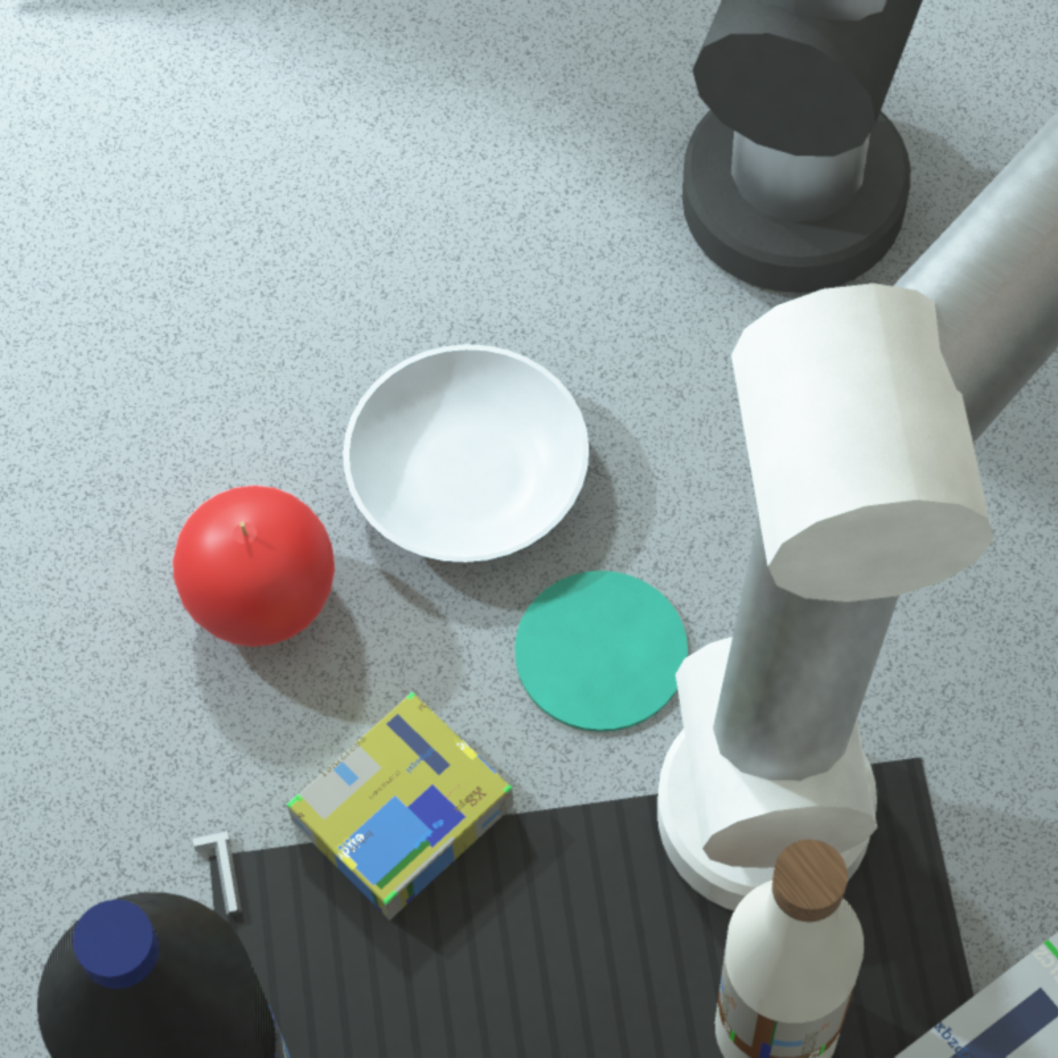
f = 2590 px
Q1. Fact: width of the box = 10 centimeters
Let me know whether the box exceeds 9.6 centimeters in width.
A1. yes

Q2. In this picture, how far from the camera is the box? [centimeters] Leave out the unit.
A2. 145

